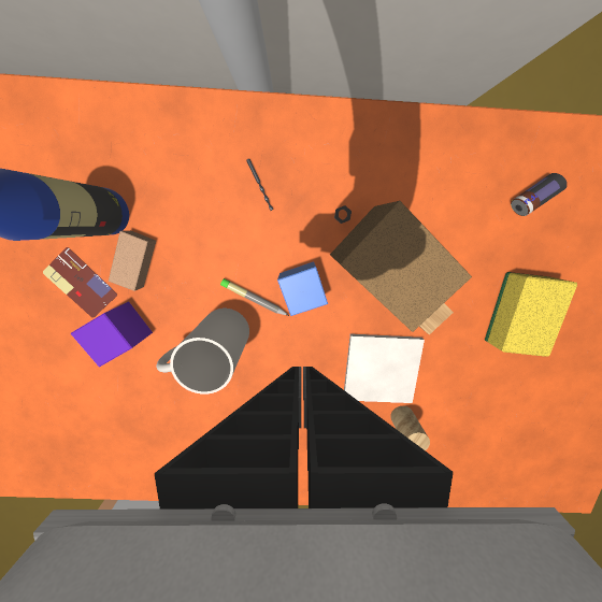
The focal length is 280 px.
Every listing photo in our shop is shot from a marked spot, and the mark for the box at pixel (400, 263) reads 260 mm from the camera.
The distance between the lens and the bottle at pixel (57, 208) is 229 mm.
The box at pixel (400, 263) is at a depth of 260 mm.
